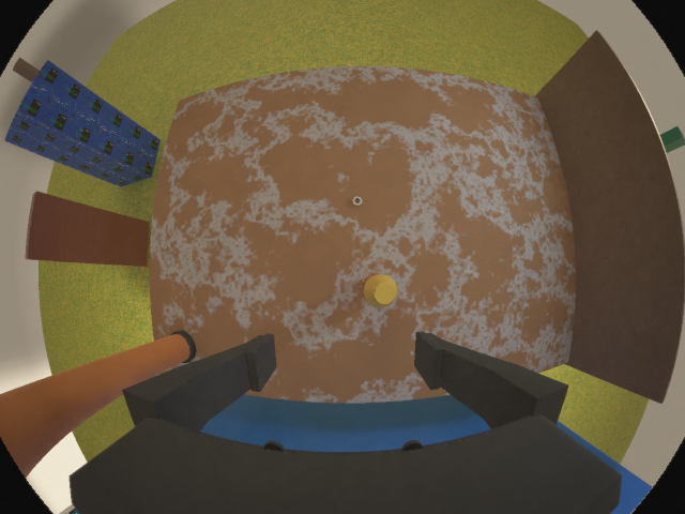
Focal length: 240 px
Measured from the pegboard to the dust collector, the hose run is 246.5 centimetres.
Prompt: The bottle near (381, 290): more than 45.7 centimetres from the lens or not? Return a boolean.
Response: False

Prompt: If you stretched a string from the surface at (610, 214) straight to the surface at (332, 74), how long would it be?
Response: 86.7 centimetres

